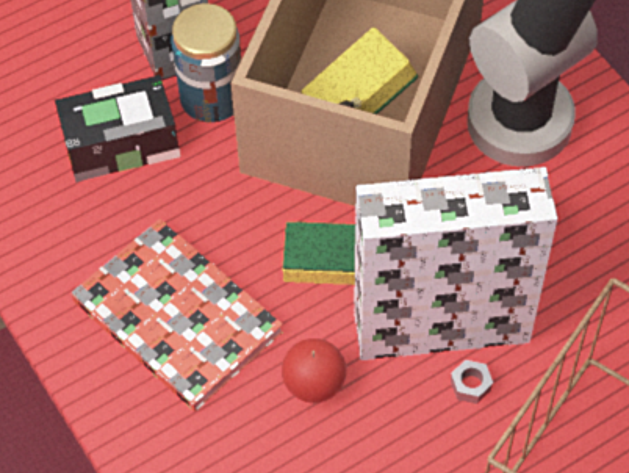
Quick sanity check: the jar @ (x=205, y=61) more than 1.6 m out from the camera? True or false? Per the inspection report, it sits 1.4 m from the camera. false
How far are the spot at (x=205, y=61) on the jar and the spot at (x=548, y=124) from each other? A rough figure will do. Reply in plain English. Straight line: 0.3 m.
